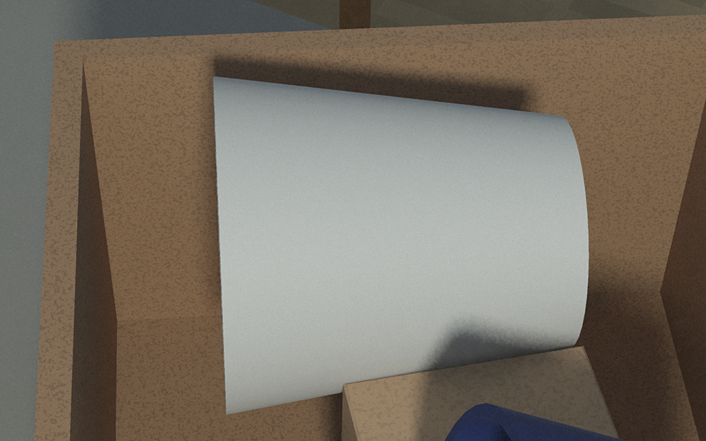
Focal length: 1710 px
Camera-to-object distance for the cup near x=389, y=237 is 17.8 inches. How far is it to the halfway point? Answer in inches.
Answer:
8.9
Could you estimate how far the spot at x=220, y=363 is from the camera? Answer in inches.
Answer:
24
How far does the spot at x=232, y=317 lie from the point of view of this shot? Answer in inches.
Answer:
17.6
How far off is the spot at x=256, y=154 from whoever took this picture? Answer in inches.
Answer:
17.8
